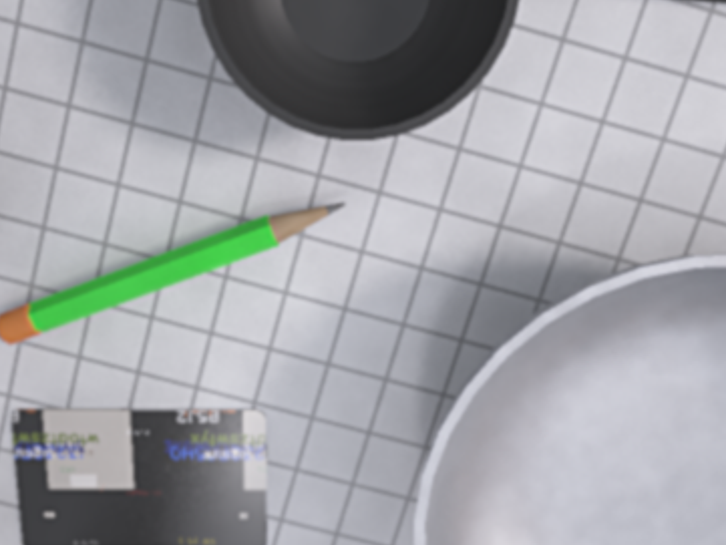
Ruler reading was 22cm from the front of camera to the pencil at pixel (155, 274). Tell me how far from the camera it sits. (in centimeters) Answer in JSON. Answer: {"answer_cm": 22}
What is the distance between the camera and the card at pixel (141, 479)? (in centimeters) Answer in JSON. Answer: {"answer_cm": 24.5}
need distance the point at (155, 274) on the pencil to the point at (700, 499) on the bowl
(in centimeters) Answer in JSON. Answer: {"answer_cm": 17}
